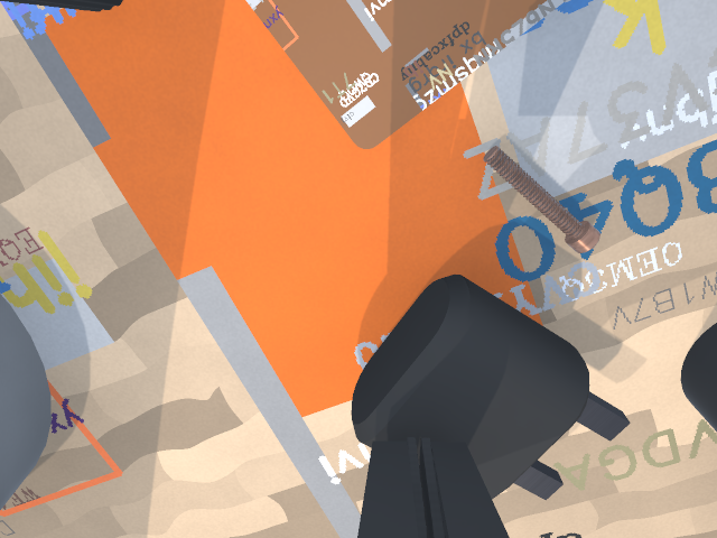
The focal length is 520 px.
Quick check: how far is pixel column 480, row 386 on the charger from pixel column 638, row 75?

7 centimeters

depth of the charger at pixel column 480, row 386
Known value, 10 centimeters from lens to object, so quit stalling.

10 centimeters

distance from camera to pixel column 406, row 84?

10 centimeters

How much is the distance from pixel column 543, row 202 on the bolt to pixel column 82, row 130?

10 centimeters

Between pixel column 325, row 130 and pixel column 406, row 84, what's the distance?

2 centimeters

